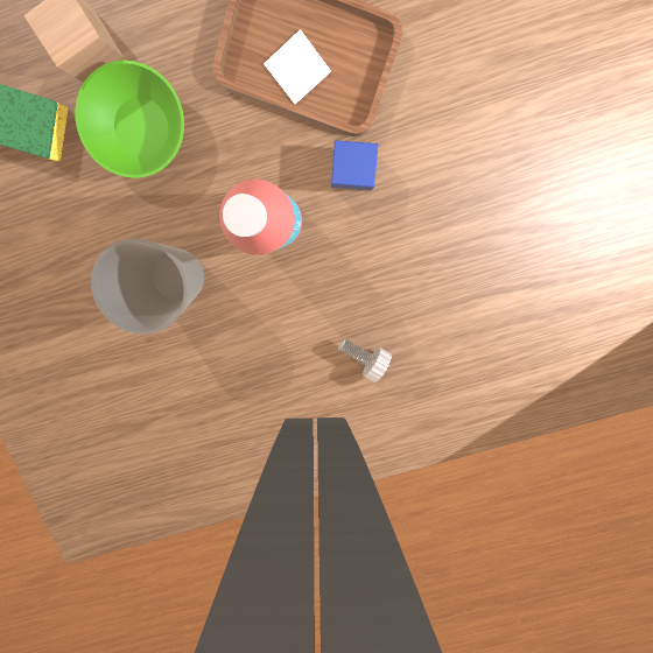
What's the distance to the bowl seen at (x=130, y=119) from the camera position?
It's 46.2 centimeters away.
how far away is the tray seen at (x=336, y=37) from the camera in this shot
The camera is 44.5 centimeters from the tray seen at (x=336, y=37).
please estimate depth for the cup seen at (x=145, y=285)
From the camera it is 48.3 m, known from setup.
It looks closer to 48.3 centimeters, so I'd double-check that 48.3 m.
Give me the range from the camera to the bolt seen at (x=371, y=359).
It's 49.7 centimeters away.
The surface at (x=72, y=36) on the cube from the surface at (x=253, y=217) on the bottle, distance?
They're about 28.3 centimeters apart.
